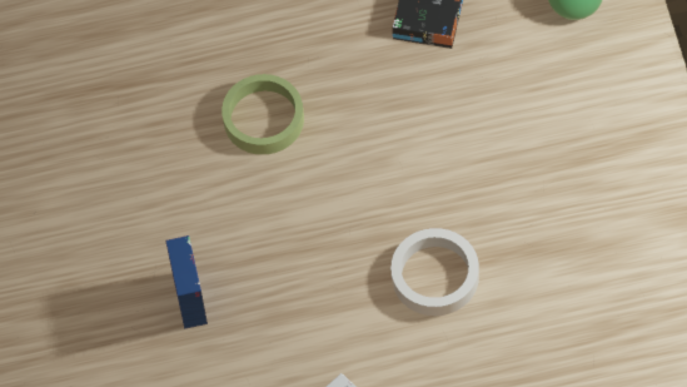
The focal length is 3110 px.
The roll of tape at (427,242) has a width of 0.1 m.
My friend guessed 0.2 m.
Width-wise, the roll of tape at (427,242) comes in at 0.1 m.
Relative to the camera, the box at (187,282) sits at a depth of 3.4 m.
